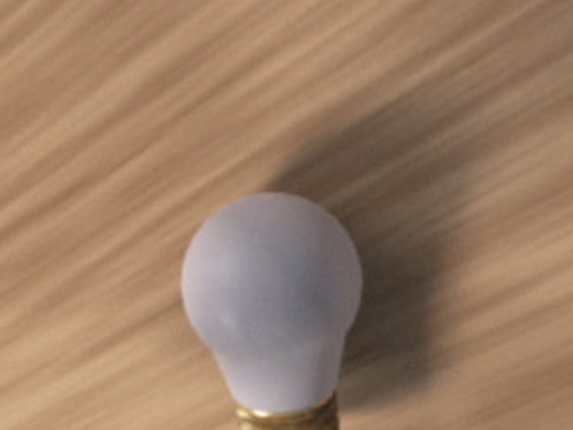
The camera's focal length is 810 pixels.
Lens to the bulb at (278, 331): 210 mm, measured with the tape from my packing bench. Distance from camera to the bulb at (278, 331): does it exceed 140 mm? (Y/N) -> Y.
